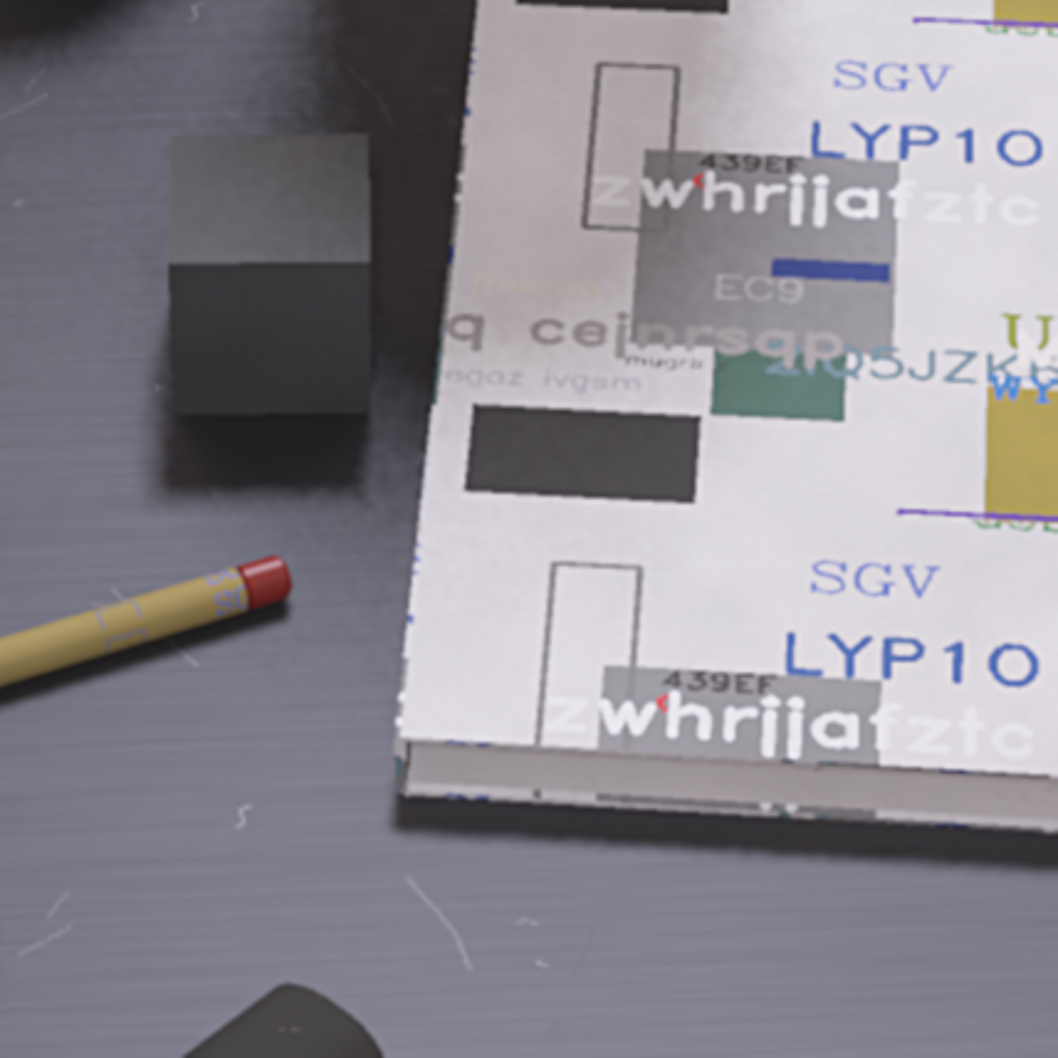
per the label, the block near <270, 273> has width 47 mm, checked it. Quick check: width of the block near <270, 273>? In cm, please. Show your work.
Actual span = 4.7 cm (from the question)
So the width is 4.7 cm.
